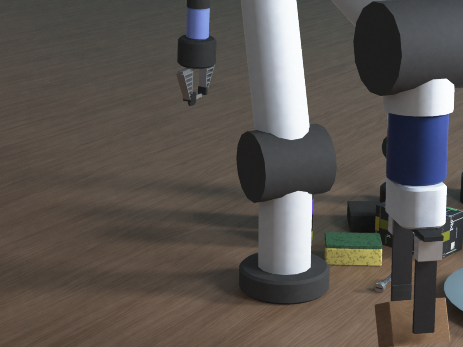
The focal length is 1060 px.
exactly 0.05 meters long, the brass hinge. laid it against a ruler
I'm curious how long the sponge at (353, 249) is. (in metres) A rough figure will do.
0.09

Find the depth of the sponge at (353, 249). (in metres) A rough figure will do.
1.61

